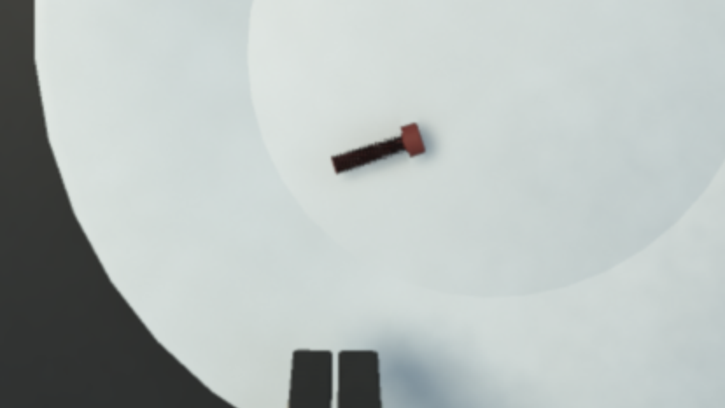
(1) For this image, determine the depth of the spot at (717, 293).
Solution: 7 inches
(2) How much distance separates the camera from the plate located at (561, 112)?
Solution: 6.9 inches
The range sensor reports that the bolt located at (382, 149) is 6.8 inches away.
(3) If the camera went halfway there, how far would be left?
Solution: 3.4 inches
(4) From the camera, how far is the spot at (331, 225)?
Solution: 7.2 inches
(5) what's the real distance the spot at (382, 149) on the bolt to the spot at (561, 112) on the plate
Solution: 1.7 inches
